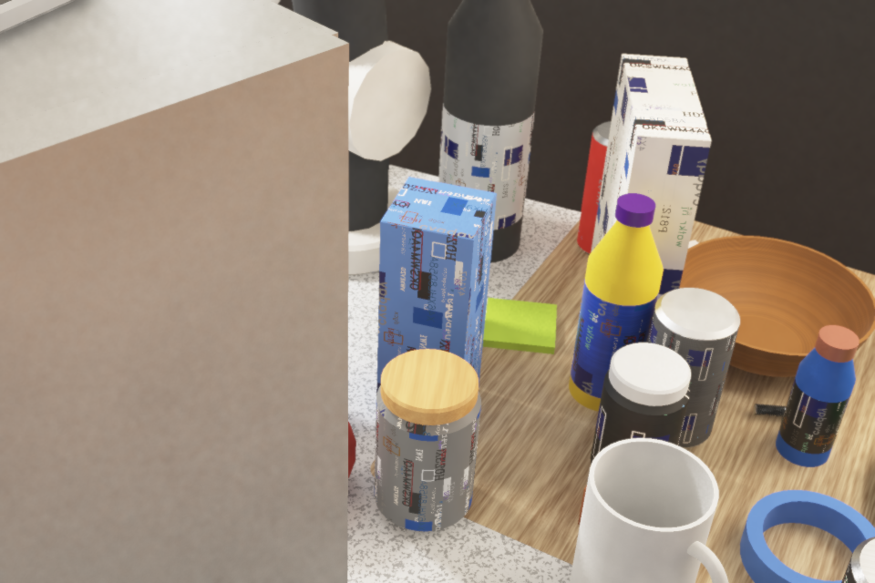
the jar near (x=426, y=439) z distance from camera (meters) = 0.77
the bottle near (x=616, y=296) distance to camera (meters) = 0.88
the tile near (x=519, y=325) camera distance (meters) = 1.03
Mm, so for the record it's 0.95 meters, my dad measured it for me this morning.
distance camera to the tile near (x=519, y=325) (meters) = 0.95
